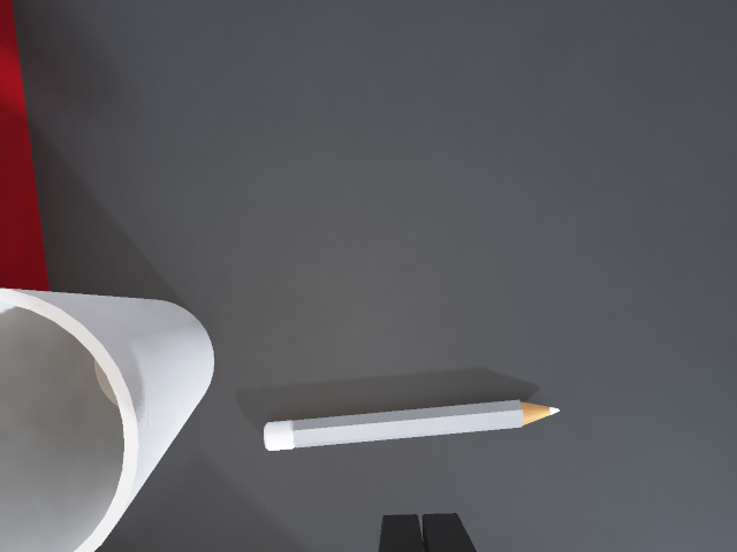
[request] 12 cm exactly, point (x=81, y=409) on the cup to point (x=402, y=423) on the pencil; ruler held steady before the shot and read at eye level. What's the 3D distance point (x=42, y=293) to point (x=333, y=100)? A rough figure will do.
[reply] Straight line: 14 cm.
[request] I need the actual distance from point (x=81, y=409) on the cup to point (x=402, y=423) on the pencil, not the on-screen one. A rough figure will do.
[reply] From what you told me, 12 cm.
